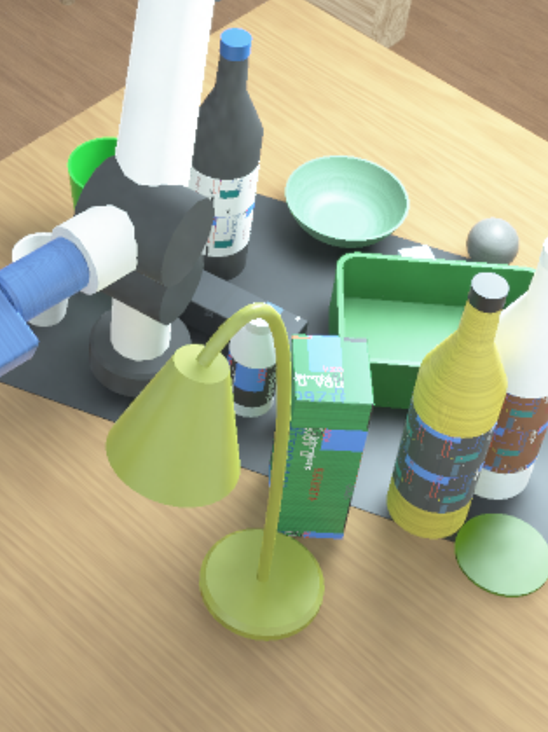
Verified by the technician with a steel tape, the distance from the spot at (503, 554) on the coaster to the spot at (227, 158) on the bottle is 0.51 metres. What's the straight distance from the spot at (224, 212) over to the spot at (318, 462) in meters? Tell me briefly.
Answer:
0.37 metres
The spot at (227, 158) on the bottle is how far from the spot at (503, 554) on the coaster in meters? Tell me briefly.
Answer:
Based on your figure, 0.51 metres.
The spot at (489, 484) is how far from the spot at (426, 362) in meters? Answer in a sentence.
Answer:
I get 0.22 metres.
